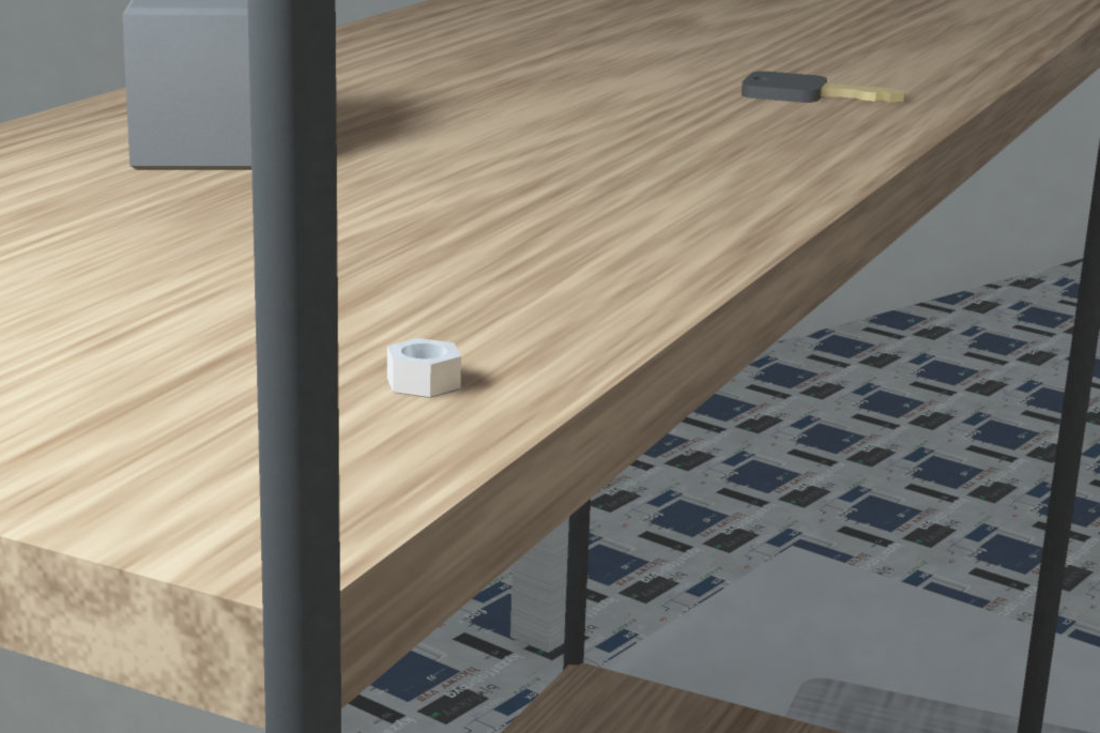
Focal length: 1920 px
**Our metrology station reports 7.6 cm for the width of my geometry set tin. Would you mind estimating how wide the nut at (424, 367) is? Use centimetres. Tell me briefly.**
About 1 cm across.

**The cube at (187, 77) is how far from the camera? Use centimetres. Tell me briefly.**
The cube at (187, 77) sits about 37.4 cm away.

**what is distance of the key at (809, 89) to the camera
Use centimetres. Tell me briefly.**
I'd estimate 44.9 cm.

